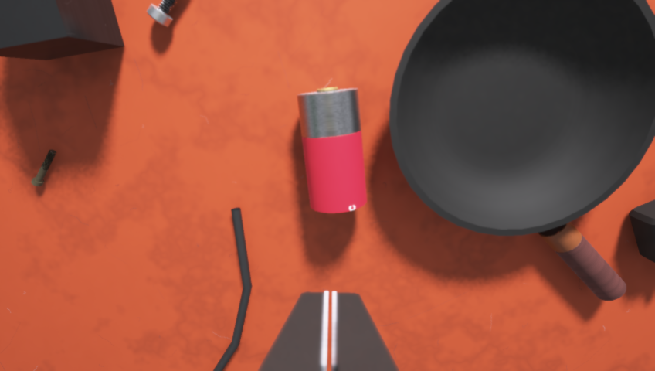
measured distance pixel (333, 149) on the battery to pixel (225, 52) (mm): 67
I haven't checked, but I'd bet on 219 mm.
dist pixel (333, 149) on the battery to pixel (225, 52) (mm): 67
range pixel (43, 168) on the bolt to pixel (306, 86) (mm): 130
